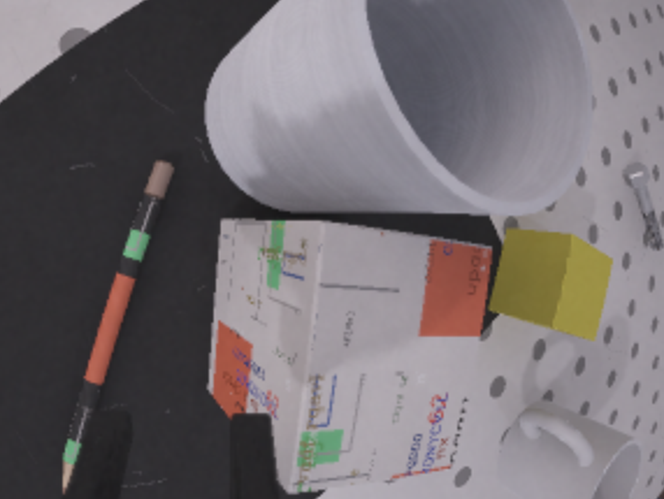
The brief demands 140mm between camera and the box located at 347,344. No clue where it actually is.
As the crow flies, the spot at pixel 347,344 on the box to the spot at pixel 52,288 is 117mm.
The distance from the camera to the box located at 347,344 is 120mm.
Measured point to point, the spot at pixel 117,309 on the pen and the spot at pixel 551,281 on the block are 204mm apart.
